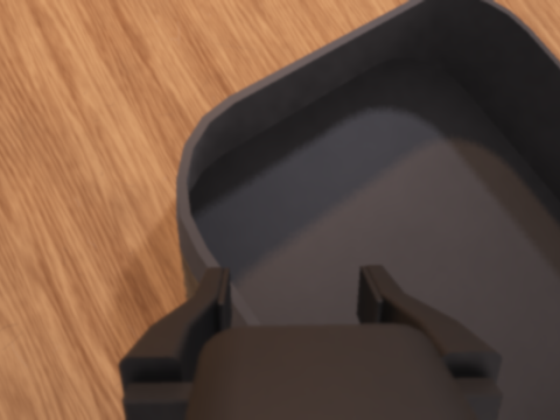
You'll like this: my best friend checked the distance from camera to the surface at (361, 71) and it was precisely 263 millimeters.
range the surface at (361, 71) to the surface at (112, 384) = 228 millimeters
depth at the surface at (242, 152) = 230 millimeters
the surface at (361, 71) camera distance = 263 millimeters
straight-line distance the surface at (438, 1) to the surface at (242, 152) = 139 millimeters
